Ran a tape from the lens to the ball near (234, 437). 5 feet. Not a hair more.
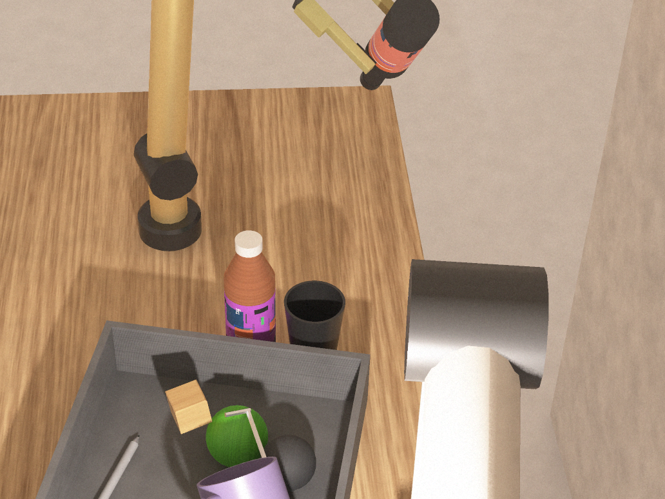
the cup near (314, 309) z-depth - 6 feet
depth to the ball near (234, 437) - 5 feet
